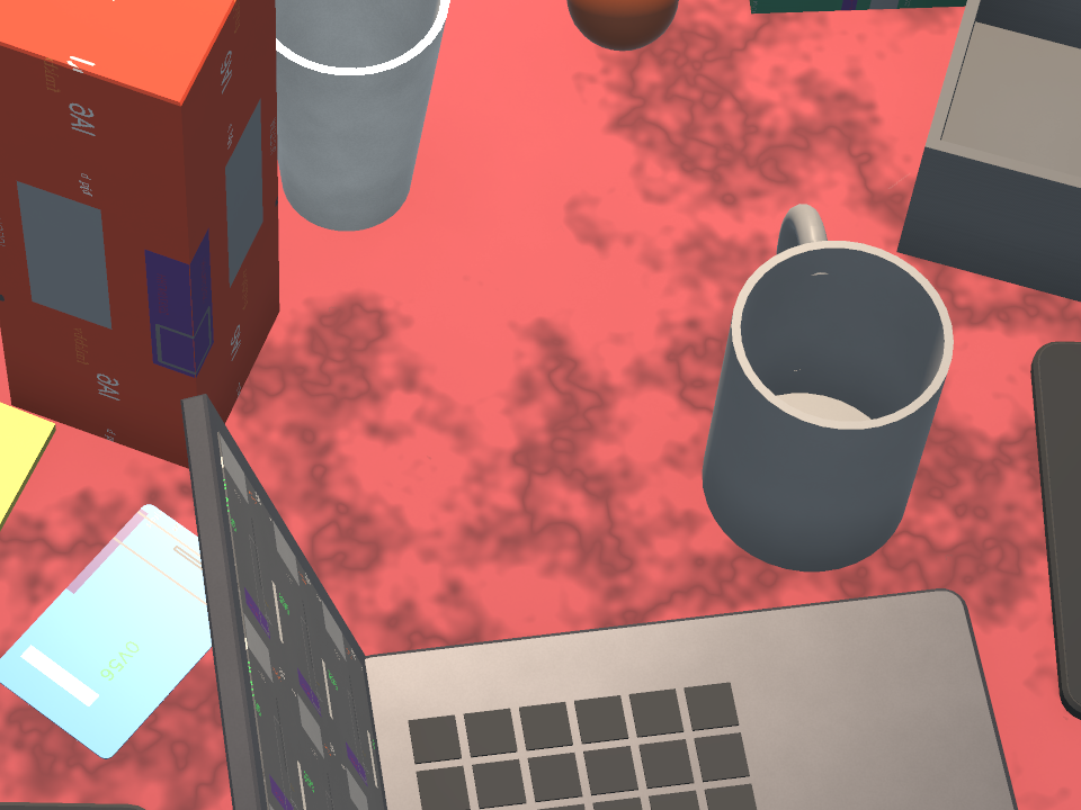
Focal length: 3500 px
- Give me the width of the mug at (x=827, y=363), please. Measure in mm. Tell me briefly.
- Measured across, the mug at (x=827, y=363) comes to 71 mm.
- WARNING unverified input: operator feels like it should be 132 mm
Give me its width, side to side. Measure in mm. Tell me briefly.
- Measured across, the mug at (x=827, y=363) comes to 71 mm.
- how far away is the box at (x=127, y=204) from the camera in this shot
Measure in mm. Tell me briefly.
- The box at (x=127, y=204) sits 1108 mm from the camera.
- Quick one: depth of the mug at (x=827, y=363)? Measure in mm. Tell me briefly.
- The mug at (x=827, y=363) has a depth from the camera of 1241 mm.
